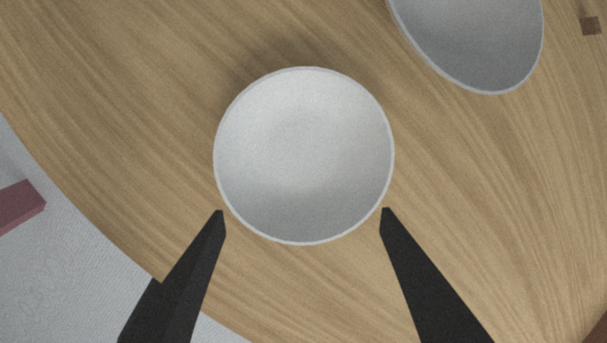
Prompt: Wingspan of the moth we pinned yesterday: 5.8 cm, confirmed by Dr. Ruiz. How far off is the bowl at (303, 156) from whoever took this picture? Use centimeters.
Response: 24 centimetres

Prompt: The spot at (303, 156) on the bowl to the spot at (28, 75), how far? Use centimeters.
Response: 30.8 centimetres

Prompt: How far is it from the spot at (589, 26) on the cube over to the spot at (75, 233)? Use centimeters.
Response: 183.4 centimetres

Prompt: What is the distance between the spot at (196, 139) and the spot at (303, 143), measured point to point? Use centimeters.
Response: 9.1 centimetres

